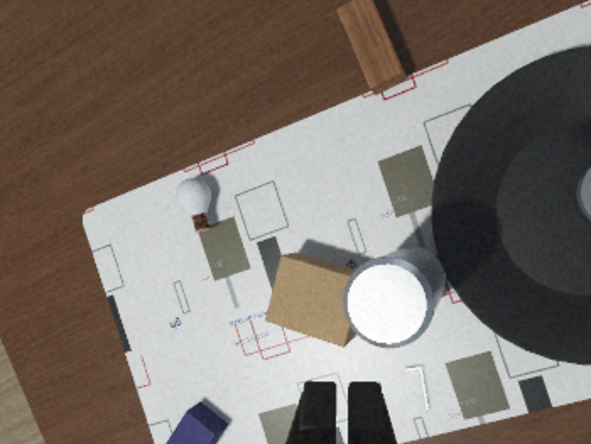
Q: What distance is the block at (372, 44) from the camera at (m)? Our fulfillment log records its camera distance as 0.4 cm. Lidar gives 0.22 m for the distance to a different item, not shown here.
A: It looks closer to 0.403 m, so I'd double-check that 0.4 cm.
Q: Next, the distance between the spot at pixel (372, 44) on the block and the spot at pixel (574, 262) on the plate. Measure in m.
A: They're about 0.225 m apart.
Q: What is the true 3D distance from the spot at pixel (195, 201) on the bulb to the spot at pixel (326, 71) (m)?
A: My estimate is 0.154 m.
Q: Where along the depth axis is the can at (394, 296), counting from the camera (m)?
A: The camera is 0.287 m from the can at (394, 296).
